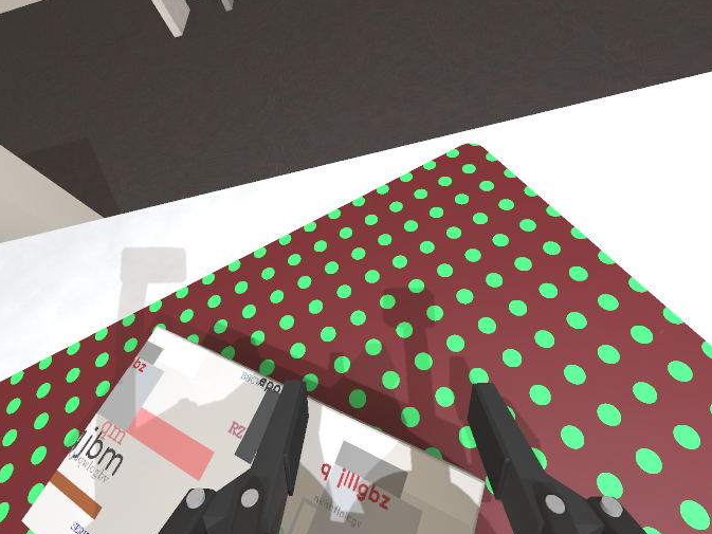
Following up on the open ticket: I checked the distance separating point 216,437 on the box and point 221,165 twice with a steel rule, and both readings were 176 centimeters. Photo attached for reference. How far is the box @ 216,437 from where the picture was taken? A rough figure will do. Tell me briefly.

It's 18 centimeters away.

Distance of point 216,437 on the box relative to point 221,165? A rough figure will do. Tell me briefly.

Straight line: 176 centimeters.

